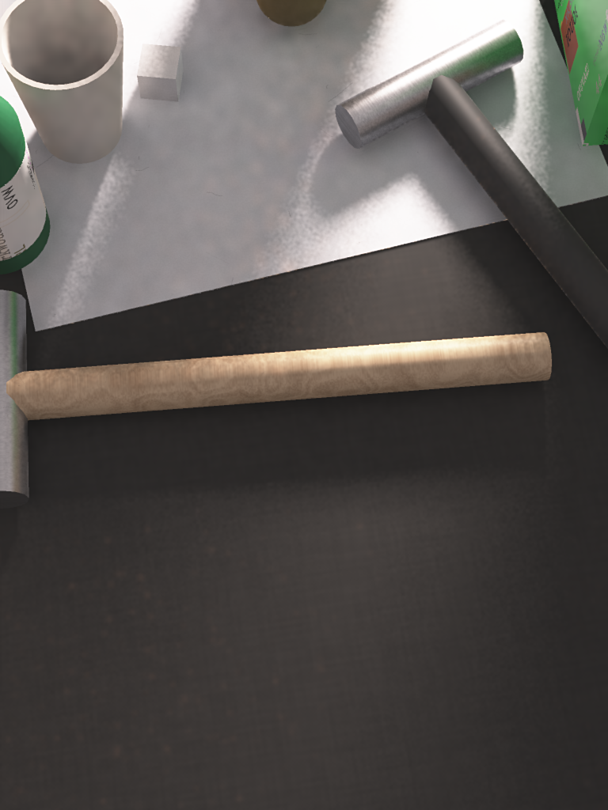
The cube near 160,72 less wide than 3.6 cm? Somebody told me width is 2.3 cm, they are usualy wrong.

Yes.

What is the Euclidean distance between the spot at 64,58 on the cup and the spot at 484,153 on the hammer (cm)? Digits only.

23.6

